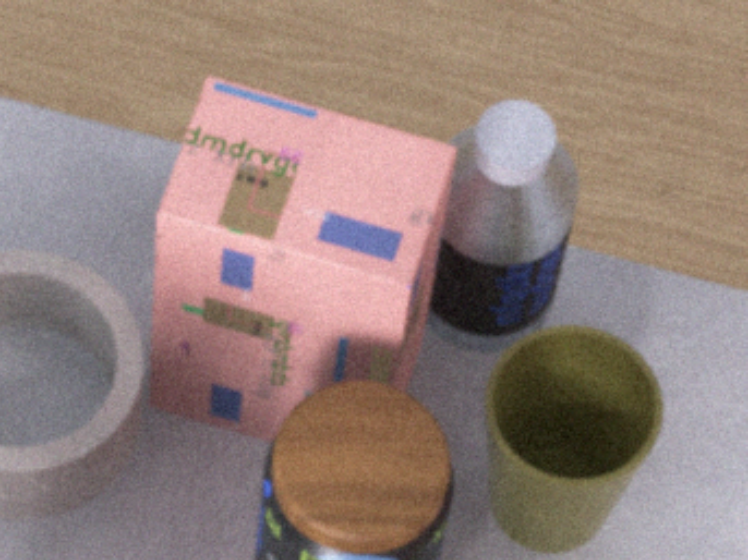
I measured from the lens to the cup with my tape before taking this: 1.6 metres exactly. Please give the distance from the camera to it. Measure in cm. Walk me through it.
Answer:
Distance = 160.0 cm (given)
Answer: 160.0 cm
